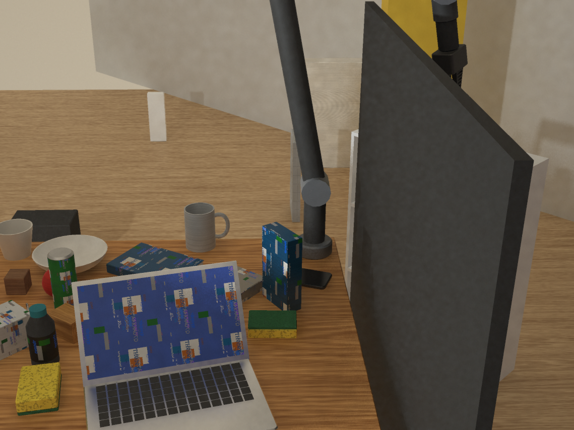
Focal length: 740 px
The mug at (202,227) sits 70.7in from the camera.
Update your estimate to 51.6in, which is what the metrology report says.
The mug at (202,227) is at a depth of 51.6in.
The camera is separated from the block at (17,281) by 46.5in.
